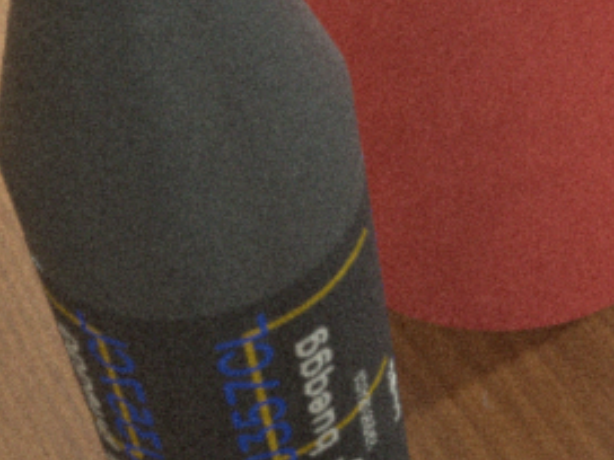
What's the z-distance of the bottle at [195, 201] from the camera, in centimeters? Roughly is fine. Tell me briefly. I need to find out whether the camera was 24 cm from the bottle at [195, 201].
Roughly 22 cm from the viewpoint.
